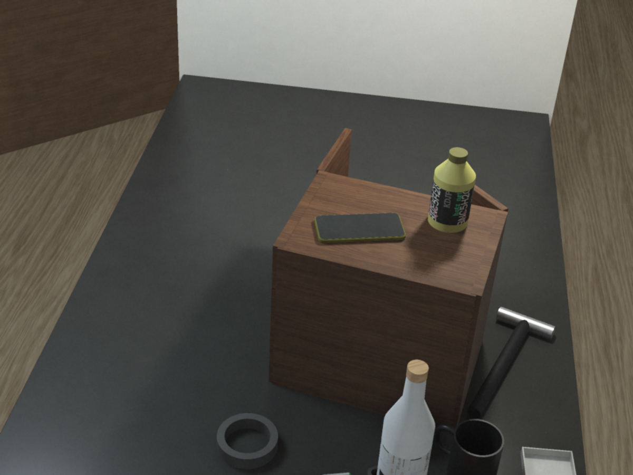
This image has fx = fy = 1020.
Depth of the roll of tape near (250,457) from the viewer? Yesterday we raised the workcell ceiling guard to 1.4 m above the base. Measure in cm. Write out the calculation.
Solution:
Actual span ~ 10.0 cm
Edge pixels: (217, 441), (277, 441)
Apparent span = 277 - 217 = 60 px
Depth = focal length * actual span / apparent span = 1020 * 10.0 / 60 = 170.0 cm
